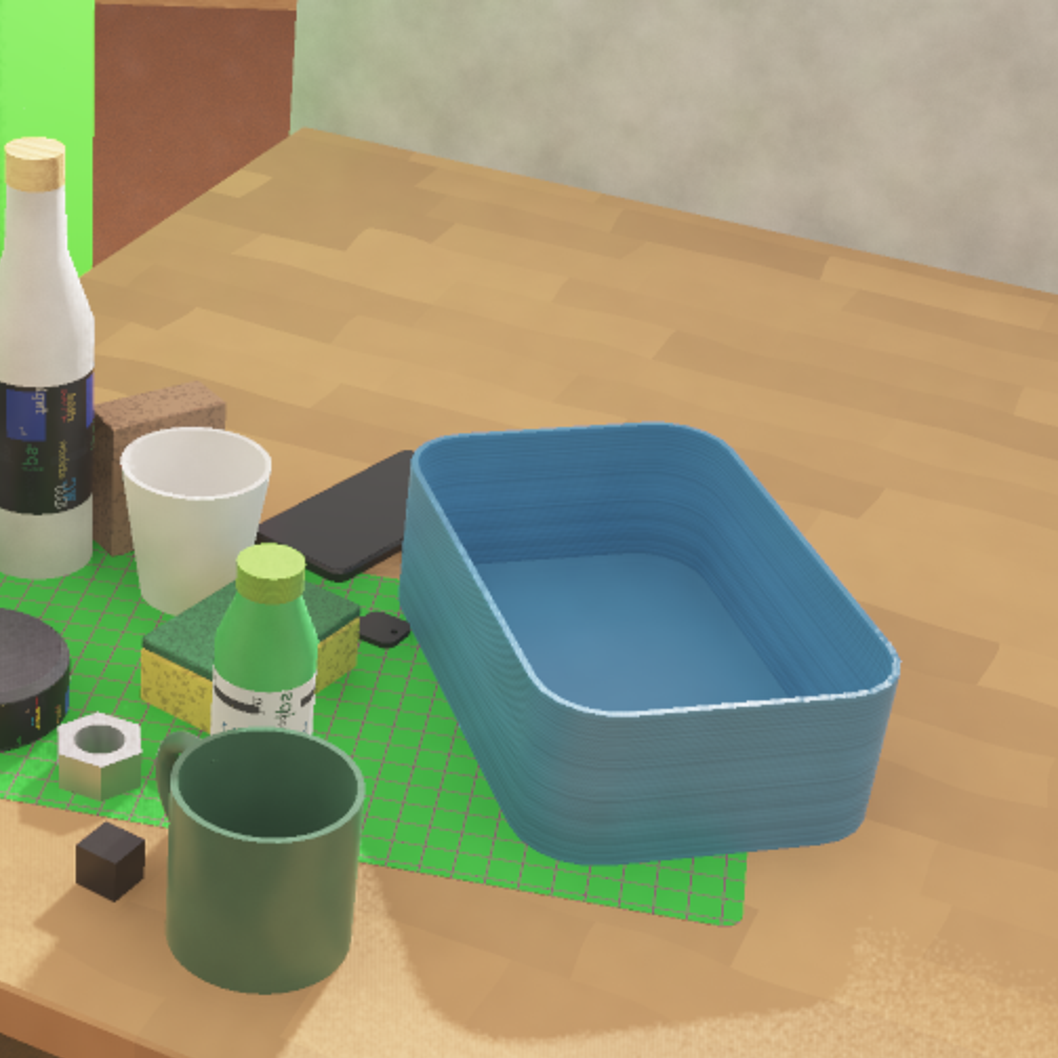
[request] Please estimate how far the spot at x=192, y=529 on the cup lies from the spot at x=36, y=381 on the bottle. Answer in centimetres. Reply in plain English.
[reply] I get 10.9 centimeters.
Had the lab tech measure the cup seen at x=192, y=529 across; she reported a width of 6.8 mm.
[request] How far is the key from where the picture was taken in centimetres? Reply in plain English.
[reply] 119.3 centimeters.
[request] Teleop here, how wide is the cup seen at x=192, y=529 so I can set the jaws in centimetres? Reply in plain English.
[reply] About 6.8 centimeters, going by the photo. Is 6.8 mm a typo?
